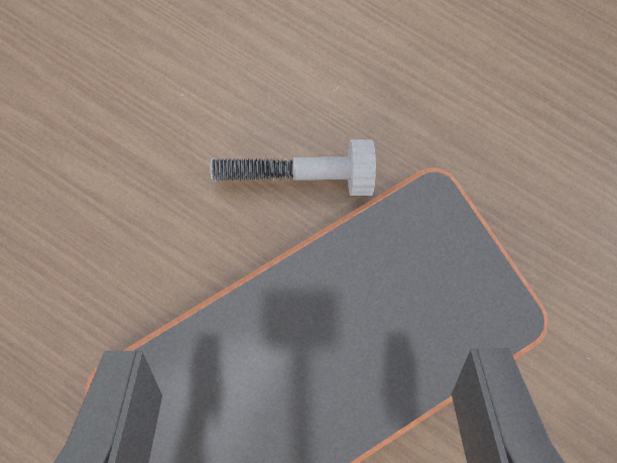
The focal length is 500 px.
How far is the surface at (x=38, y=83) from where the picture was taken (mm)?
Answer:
185 mm.
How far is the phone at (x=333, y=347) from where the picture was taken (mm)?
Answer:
163 mm.
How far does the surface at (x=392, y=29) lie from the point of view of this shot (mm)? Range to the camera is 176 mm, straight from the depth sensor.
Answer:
176 mm.
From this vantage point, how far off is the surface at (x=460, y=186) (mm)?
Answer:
160 mm.
